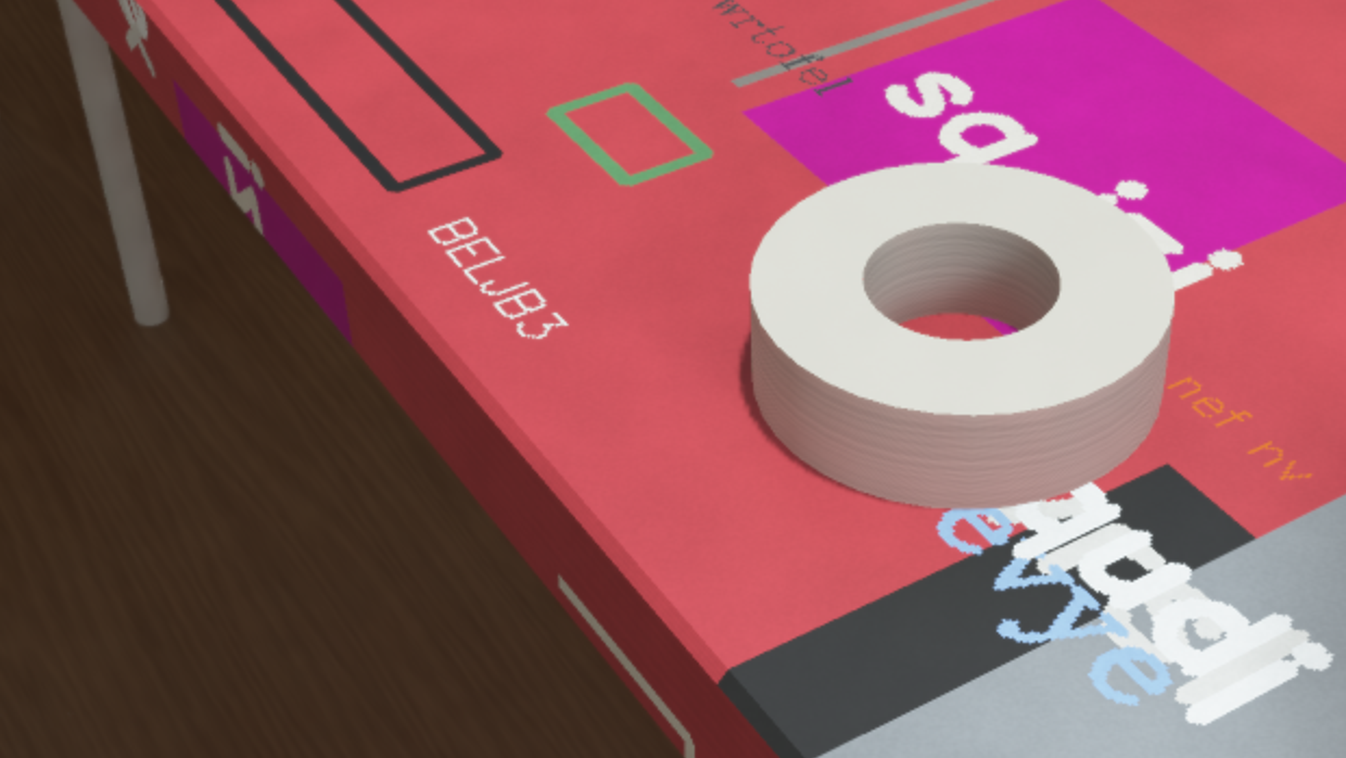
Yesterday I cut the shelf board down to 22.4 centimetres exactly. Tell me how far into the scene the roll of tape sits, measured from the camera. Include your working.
Actual size ≈ 6.5 cm
Endpoints: (752, 336), (1169, 336)
Size in the image = 1169 − 752 = 417 px
Focal length ≈ 2240 px
Depth = focal length × actual size / size in the image = 2240 × 6.5 / 417 = 34.9 cm
